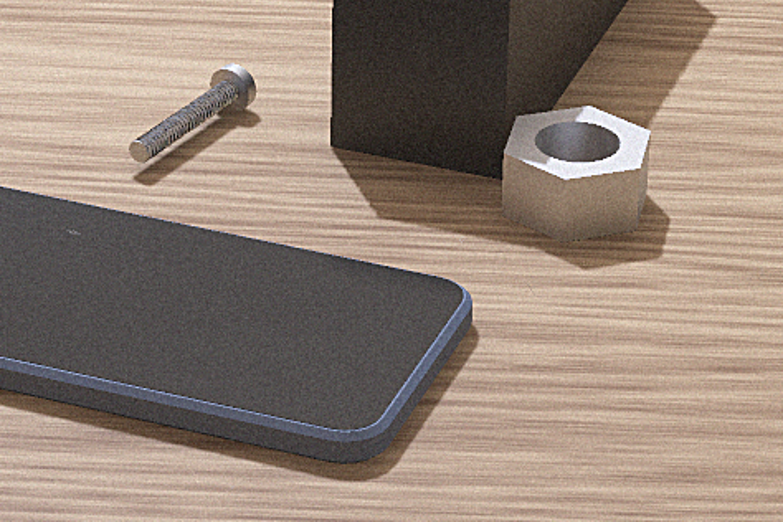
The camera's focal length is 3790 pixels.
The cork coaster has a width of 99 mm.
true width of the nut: 33 mm
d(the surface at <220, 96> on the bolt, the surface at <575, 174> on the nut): 100 mm
